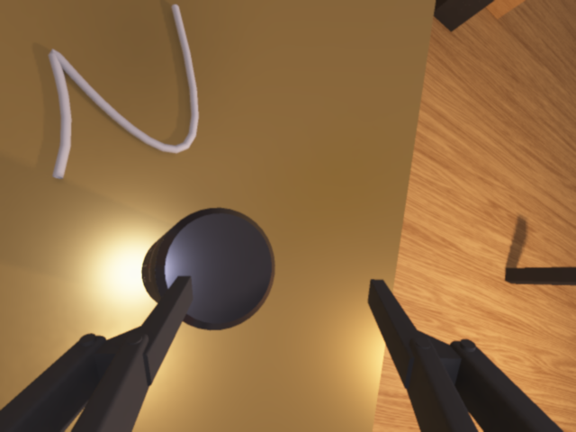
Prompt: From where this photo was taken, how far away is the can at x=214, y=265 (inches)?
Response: 7

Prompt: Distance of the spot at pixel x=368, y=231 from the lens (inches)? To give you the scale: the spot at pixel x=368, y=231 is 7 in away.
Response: 7

